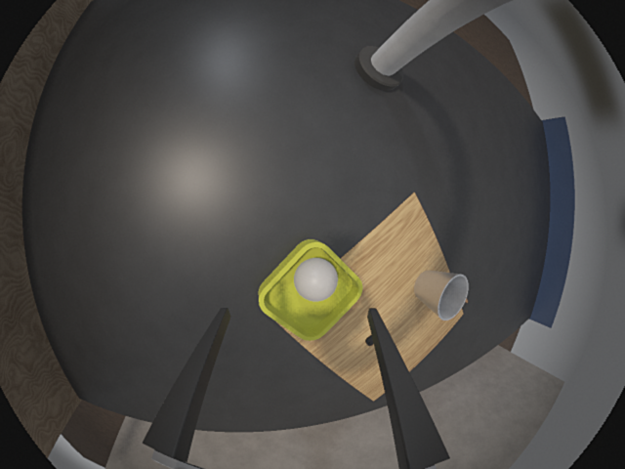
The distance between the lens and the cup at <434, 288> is 31cm.
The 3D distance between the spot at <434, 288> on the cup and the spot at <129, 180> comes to 49cm.
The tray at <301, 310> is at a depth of 31cm.
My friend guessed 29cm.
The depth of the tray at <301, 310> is 31cm.
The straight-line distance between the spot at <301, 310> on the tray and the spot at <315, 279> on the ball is 9cm.
